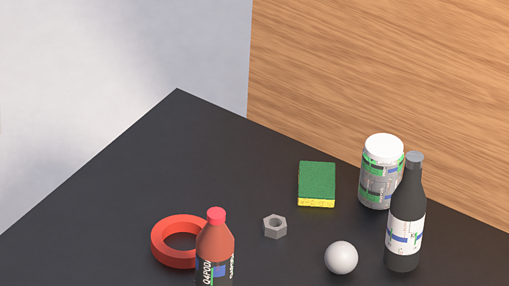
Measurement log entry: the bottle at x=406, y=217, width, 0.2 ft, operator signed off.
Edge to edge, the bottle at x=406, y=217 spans 0.2 ft.
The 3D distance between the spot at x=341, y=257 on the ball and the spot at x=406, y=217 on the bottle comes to 0.4 ft.
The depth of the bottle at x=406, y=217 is 9.4 ft.
